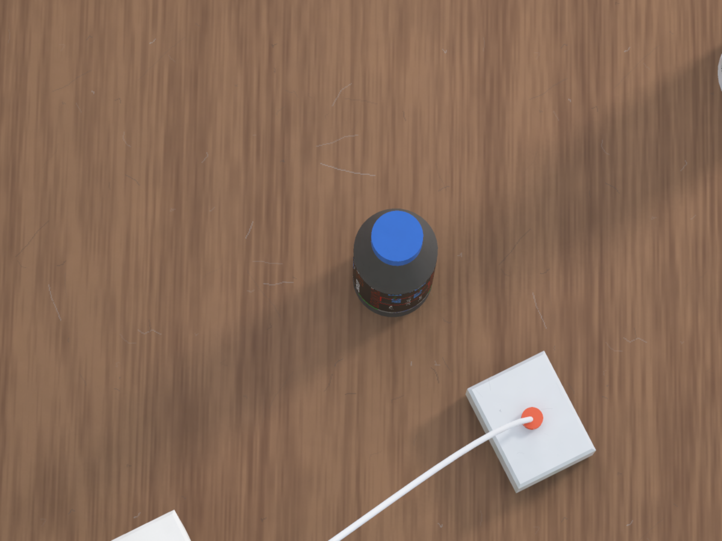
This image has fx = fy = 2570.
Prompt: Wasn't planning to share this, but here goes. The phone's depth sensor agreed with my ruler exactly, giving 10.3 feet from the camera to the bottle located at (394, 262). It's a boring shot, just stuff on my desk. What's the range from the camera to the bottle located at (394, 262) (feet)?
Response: 10.3

